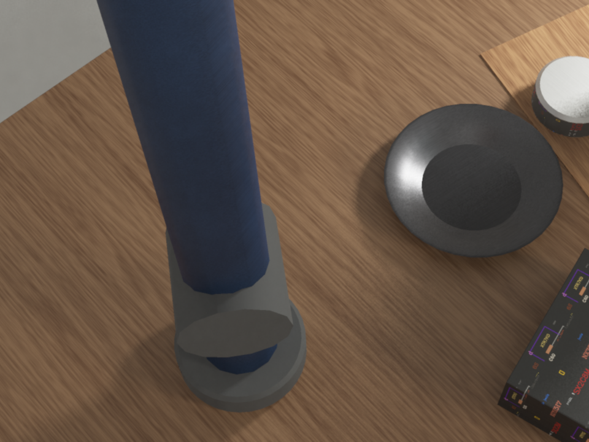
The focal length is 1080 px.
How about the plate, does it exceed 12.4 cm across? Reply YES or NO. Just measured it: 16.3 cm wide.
YES.
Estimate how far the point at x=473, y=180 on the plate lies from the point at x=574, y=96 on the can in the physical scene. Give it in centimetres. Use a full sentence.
The Euclidean distance from the point at x=574, y=96 on the can to the point at x=473, y=180 on the plate measures 12.5 cm.
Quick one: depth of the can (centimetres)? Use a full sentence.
The distance from the camera to the can is 101.8 cm.
